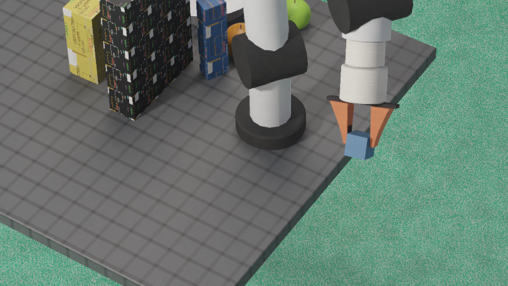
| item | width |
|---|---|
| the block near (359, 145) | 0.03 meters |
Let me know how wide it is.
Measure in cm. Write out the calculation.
Physical size ≈ 3.0 cm (your figure)
So the width is 3.0 cm.
